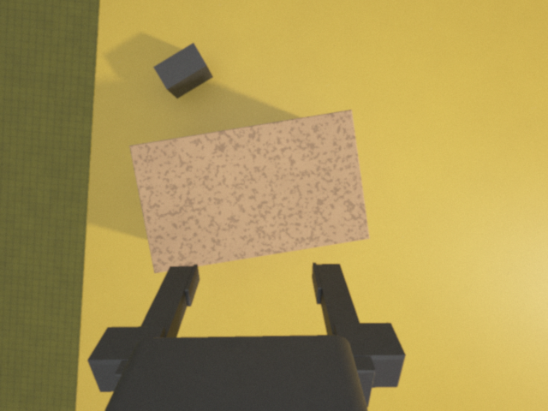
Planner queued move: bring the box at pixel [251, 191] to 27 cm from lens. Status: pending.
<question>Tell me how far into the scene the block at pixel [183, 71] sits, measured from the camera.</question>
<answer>28.8 cm</answer>
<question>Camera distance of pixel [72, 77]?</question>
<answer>104.6 cm</answer>
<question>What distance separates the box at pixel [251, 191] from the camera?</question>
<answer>24.2 cm</answer>
